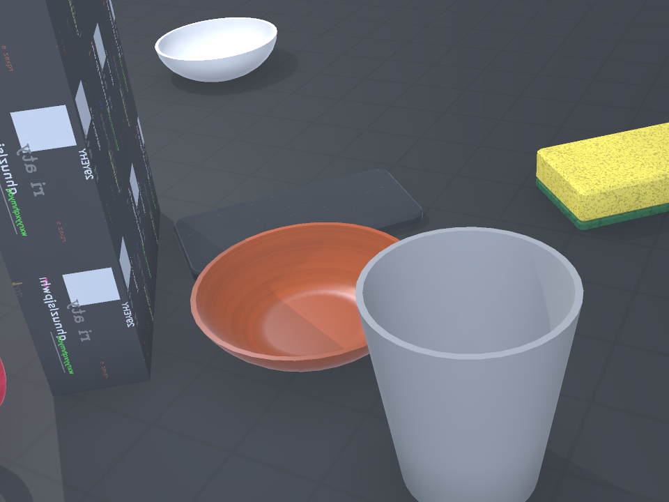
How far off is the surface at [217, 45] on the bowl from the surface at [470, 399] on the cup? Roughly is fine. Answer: 25 in
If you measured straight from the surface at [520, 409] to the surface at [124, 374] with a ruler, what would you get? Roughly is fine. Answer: 9 in
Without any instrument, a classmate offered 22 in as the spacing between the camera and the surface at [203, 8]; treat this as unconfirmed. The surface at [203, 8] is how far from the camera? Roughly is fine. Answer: 41 in
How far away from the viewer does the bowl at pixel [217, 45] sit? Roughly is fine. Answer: 35 in
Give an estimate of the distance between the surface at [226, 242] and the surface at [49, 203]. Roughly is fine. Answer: 7 in
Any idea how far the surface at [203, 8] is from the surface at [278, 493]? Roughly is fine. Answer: 30 in
